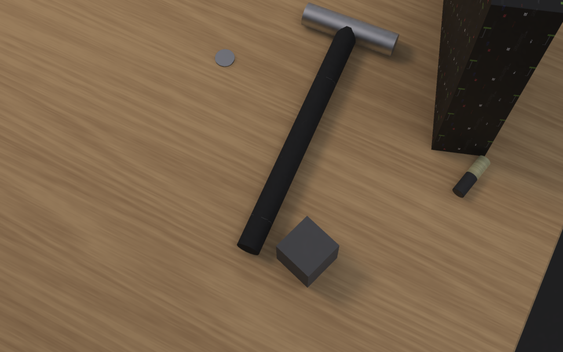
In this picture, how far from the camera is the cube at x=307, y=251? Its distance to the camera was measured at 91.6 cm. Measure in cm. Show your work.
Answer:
Distance from the camera ≈ 91.6 cm (from the question)
There's nothing to calculate: the depth is 91.6 cm.
